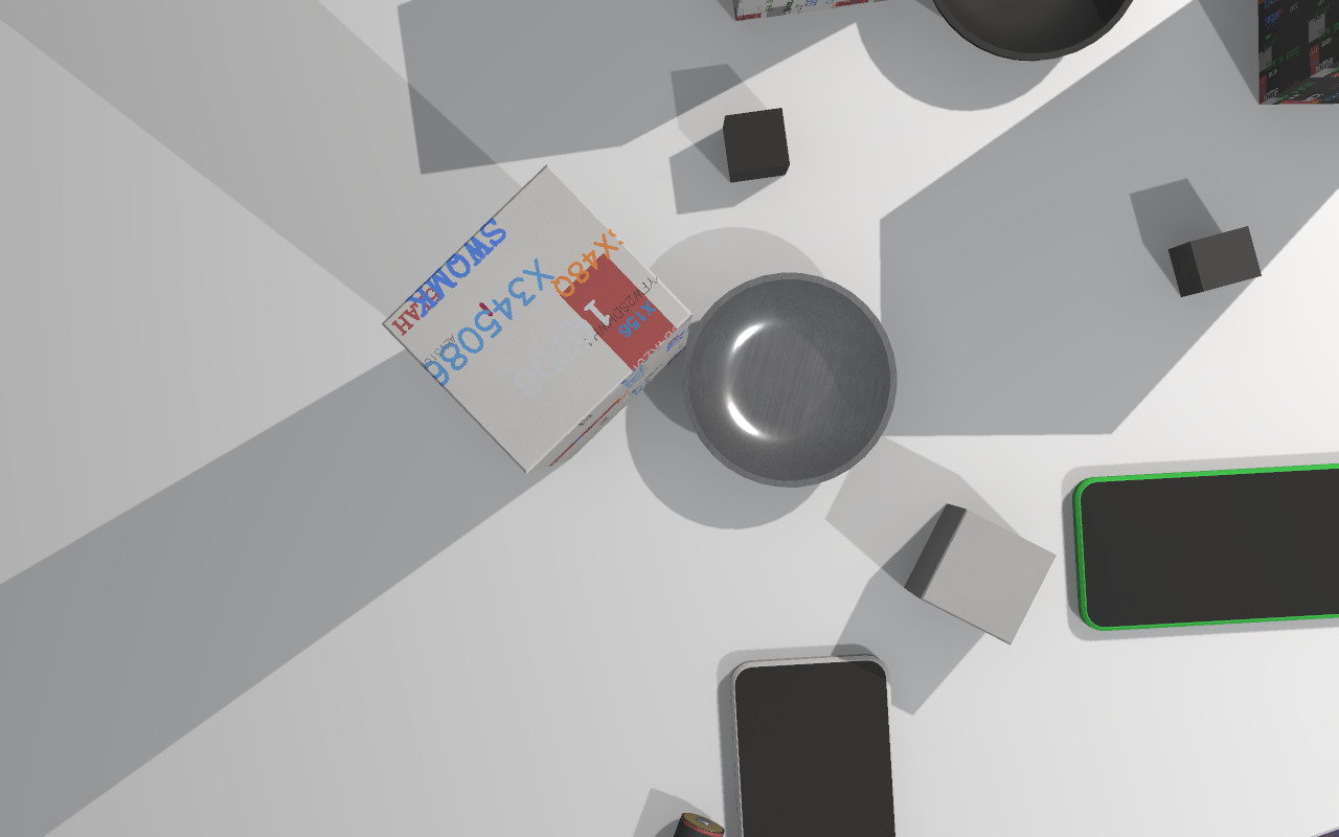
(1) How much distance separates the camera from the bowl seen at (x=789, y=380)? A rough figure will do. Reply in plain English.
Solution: It's 25 inches away.
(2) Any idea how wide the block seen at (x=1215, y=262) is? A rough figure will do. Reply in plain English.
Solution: 1 inch, roughly.
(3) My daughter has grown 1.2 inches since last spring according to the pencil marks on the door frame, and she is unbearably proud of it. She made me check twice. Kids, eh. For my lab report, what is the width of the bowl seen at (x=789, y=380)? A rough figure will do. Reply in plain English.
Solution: I'd estimate 4 inches.
